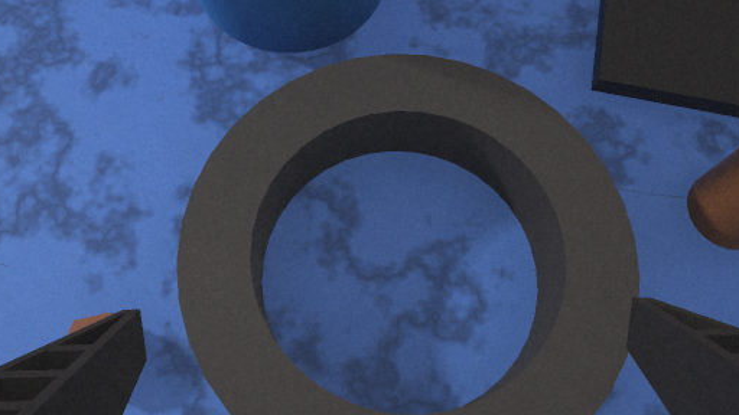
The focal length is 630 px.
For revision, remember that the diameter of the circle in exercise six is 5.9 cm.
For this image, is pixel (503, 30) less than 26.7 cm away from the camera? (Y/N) Y
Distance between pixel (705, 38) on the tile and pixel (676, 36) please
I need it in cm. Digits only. 0.9
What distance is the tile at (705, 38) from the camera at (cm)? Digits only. 19.9
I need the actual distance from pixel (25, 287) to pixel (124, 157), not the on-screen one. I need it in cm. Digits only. 4.5
